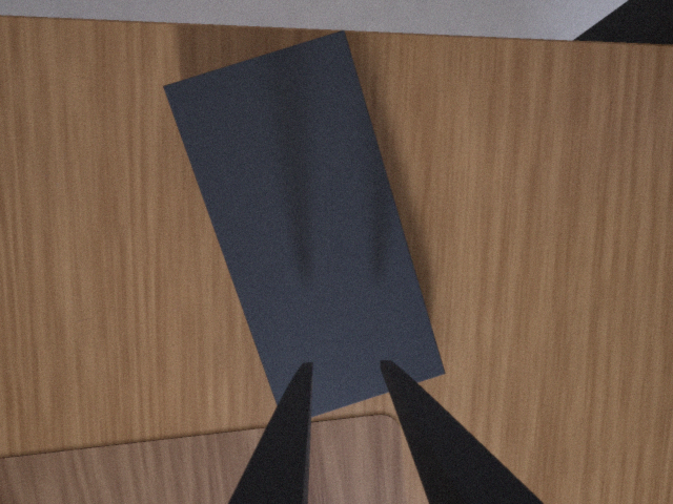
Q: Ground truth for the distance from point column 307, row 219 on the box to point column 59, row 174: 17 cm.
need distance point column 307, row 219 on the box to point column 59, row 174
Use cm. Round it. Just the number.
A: 17
